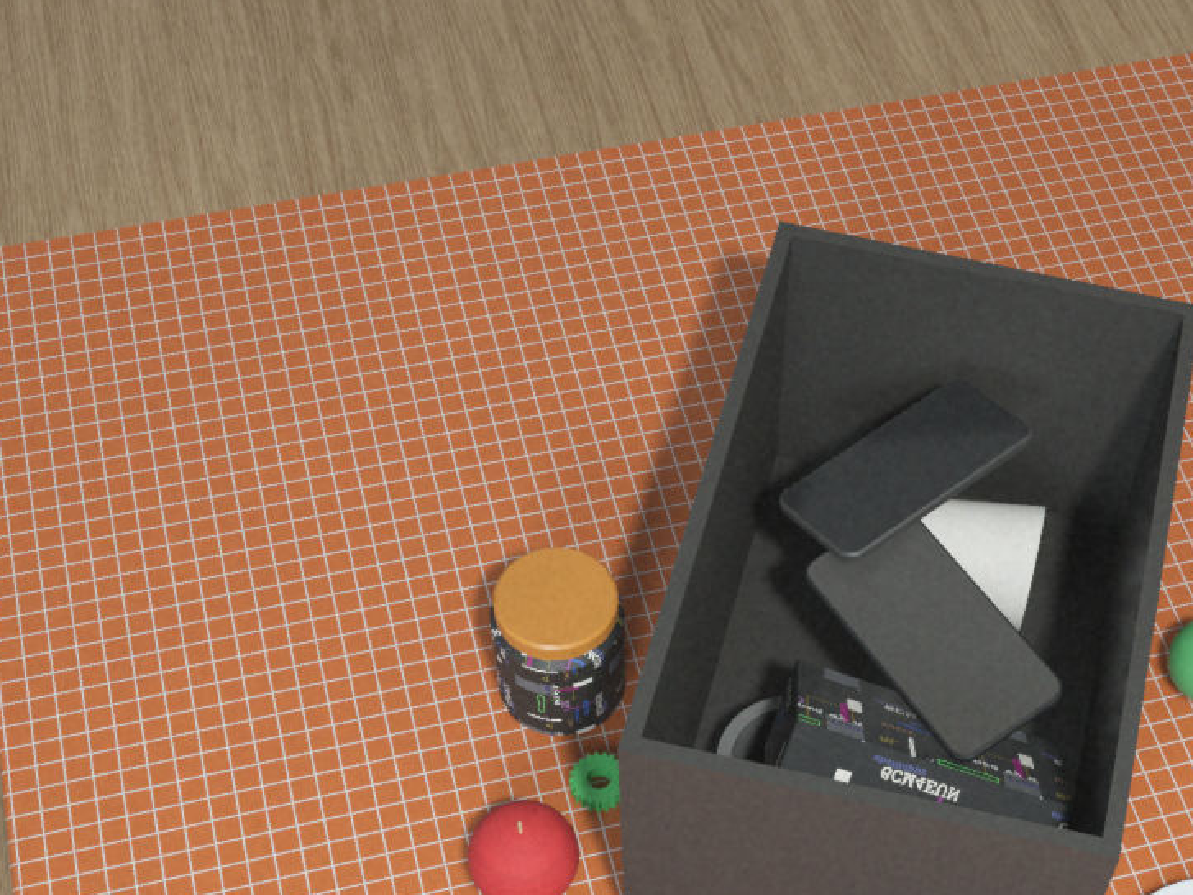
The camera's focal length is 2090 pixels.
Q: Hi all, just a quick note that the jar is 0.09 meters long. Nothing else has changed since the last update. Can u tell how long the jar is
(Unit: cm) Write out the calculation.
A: True span ≈ 9.0 cm (as stated)
Answer: 9.0 cm
